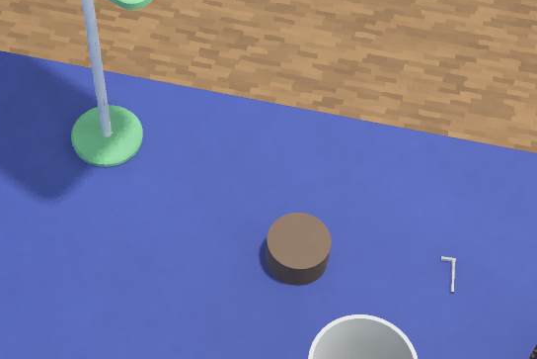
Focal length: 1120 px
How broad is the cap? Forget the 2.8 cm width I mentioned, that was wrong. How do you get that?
Depth ≈ 90.8 cm
Edge pixels: (267, 244), (328, 253)
Size in pixels = sqrt((328 - 267)^2 + (253 - 244)^2) = 62 px
Actual size = depth * size in pixels / focal length = 90.8 * 62 / 1120 = 5.0 cm
